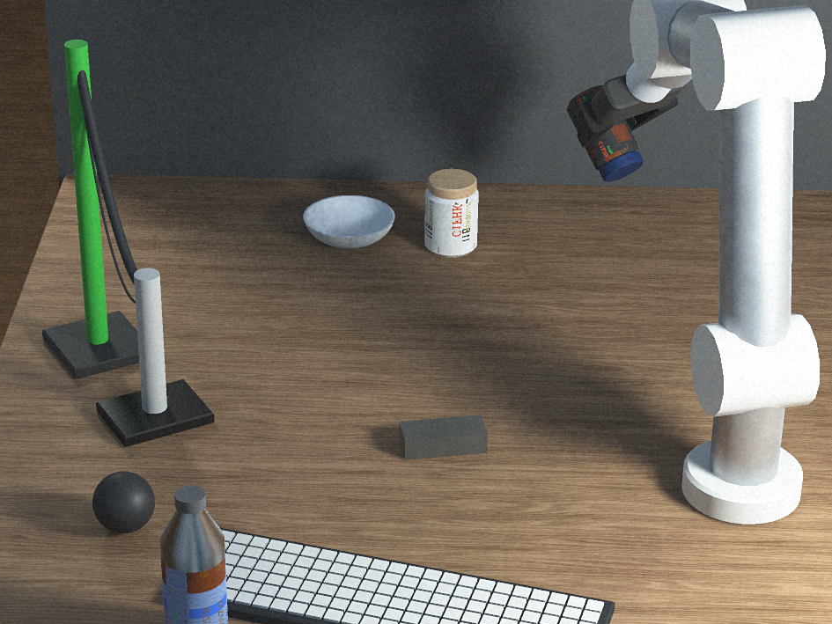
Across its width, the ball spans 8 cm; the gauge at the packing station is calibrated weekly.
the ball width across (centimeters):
8
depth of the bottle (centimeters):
267
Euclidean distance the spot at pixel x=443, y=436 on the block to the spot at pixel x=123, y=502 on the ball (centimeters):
47
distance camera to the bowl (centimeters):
369
